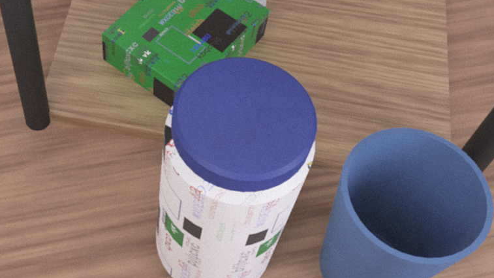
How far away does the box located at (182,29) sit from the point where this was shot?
48.8 centimeters
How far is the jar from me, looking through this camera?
30.9 centimeters
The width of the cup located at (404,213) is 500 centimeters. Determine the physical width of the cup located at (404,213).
500 centimeters can't be right. It looks like about 7 centimeters.
